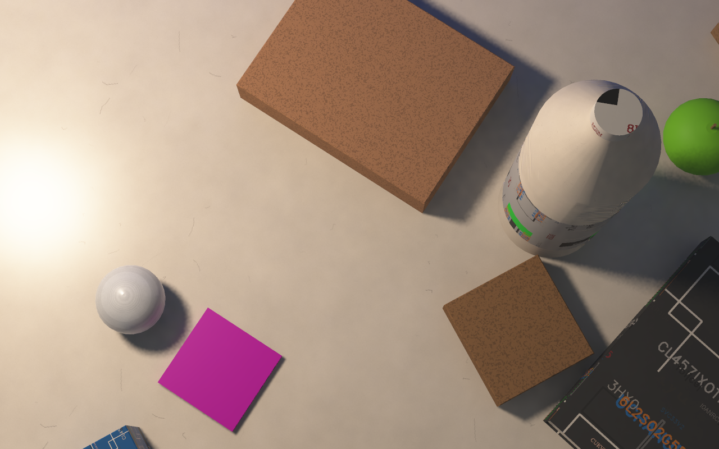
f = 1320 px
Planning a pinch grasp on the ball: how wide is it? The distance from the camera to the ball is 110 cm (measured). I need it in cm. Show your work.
Distance from the camera ≈ 110.0 cm, as given
Edges: (99, 284), (160, 314)
Size in the image = √((160 - 99)² + (314 - 284)²) = 68 px
Actual size = distance from the camera · size in the image / focal length = 110.0 · 68 / 1320 = 5.7 cm
